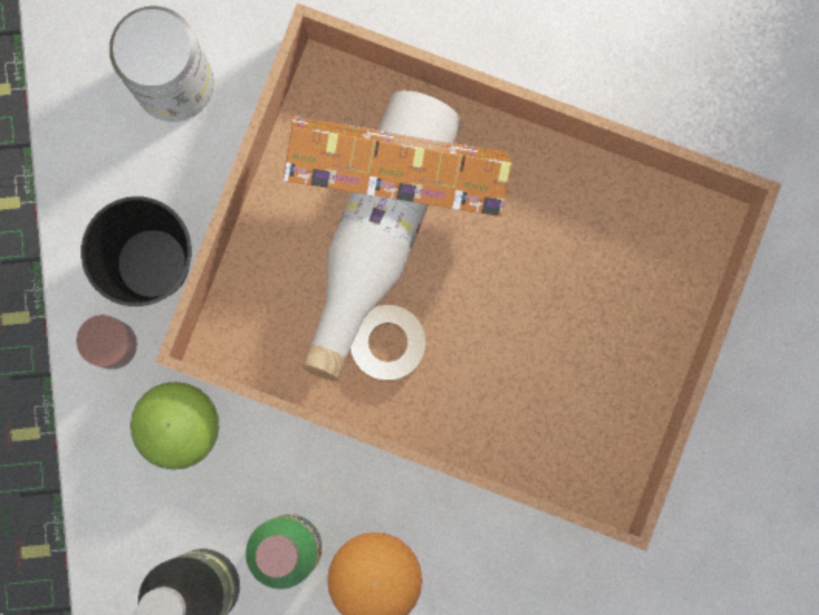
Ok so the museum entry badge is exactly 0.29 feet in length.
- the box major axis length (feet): 0.5
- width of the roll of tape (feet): 0.2
